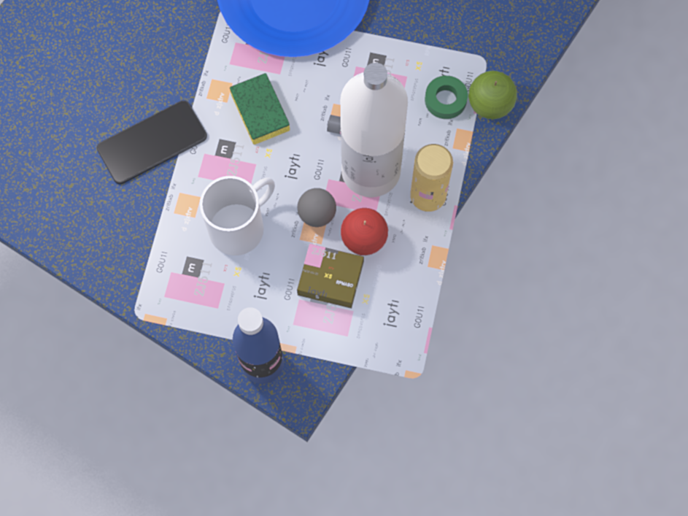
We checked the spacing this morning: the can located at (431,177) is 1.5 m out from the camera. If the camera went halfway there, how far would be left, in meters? 0.75
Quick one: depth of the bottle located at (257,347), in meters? 1.4
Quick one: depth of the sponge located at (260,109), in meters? 1.64
